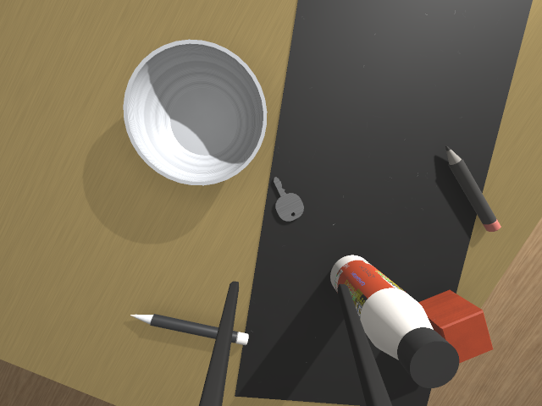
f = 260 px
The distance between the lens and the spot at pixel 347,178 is 26.1 cm.
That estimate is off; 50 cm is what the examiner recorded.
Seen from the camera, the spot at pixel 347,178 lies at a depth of 50 cm.
